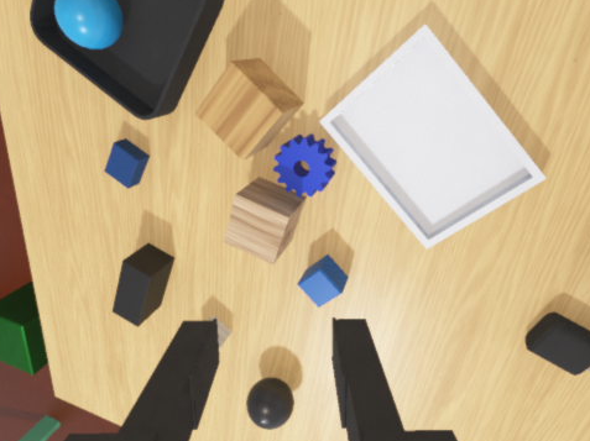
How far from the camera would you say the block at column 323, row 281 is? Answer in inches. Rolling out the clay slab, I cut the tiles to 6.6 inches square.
around 11.3 inches
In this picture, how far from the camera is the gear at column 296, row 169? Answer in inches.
around 10.7 inches
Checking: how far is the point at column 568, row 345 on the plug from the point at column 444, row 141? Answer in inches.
around 6 inches
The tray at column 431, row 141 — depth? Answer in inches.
around 9.7 inches
